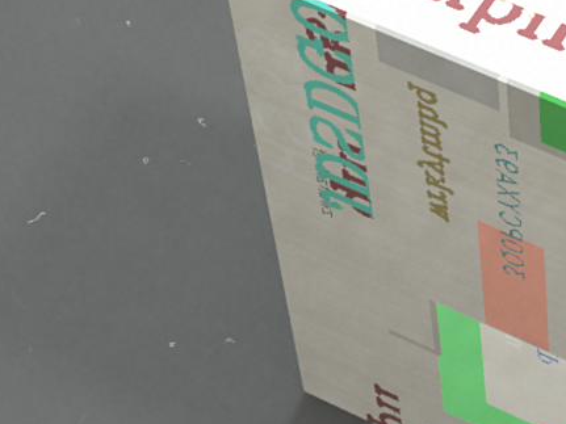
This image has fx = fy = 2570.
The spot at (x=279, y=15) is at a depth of 477 mm.
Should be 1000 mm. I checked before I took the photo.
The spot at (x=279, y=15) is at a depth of 1000 mm.
